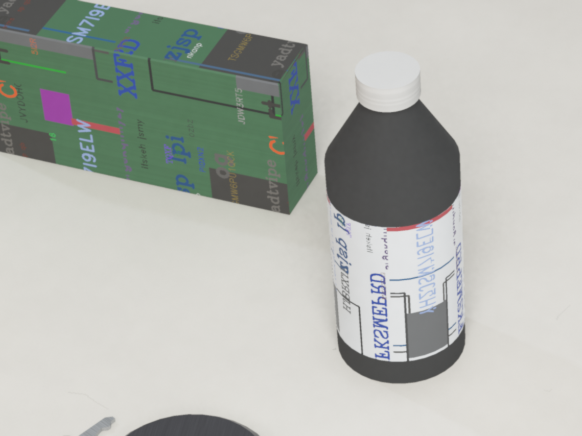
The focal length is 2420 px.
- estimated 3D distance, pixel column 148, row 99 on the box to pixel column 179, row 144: 3.1 cm.
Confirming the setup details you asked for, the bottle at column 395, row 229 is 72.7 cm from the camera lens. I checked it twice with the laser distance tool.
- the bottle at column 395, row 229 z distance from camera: 72.7 cm.
